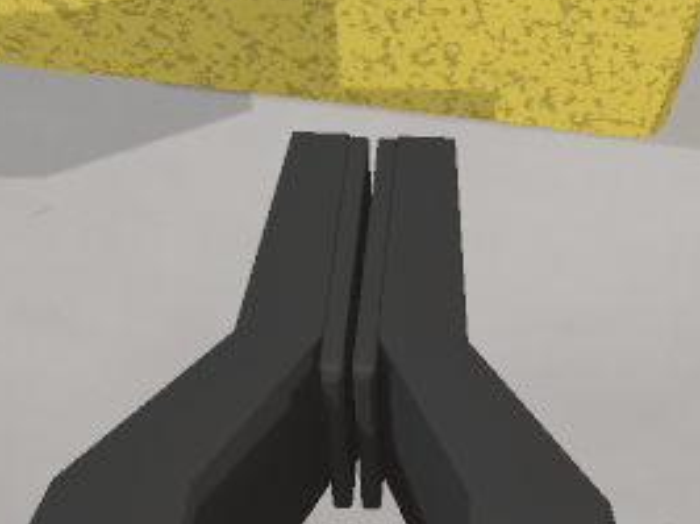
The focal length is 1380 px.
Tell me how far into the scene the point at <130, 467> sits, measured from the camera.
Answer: 0.107 m
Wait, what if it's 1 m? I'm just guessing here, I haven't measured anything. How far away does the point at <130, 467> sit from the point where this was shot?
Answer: 0.107 m
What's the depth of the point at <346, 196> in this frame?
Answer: 0.125 m
